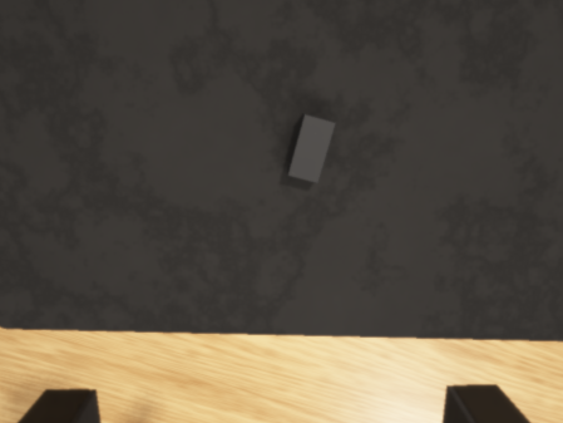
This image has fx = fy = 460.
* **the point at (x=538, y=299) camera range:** 0.425 m
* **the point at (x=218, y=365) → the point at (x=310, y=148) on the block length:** 0.222 m
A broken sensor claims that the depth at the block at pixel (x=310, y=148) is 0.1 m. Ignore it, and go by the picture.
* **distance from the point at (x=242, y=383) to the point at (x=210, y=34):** 0.31 m
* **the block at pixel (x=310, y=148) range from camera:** 0.369 m
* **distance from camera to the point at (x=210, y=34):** 0.361 m
